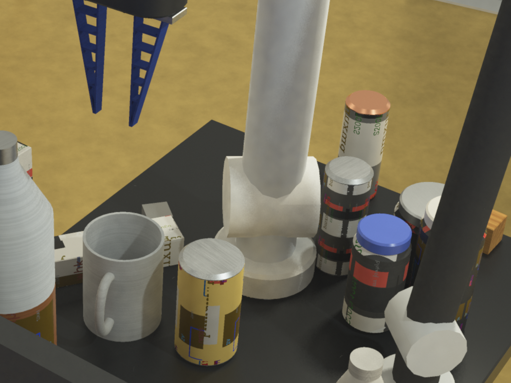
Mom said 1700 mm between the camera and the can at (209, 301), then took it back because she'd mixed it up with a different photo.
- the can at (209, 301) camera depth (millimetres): 1224
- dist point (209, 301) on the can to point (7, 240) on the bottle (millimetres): 252
